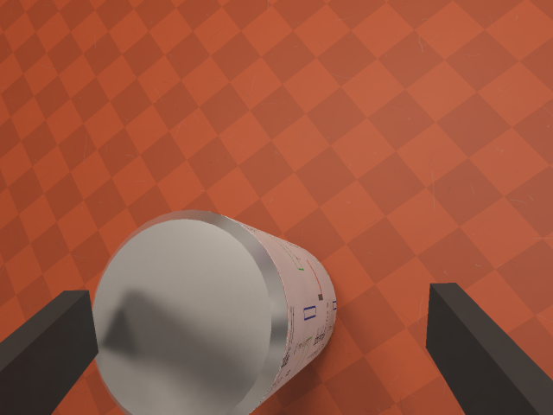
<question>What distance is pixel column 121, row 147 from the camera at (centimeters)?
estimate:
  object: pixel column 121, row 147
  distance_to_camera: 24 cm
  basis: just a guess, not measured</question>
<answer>Approximately 28.6cm</answer>
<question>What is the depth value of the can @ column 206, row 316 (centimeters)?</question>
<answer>Approximately 12.5cm</answer>
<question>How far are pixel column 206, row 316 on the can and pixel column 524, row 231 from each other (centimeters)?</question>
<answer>Approximately 16.8cm</answer>
